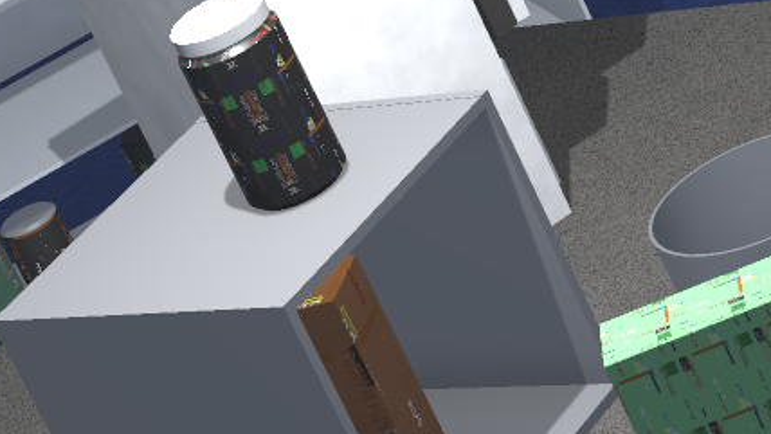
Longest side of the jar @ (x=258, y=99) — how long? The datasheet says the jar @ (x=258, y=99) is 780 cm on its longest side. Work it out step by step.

780 cm can't be right, so I'll go by the picture.
Depth ≈ 273.0 cm
Endpoints: (208, 0), (307, 198)
Size in the image = √((307 − 208)² + (198 − 0)²) = 221 px
Focal length ≈ 3860 px
True size = depth × size in the image / focal length = 273.0 × 221 / 3860 = 15.6 cm
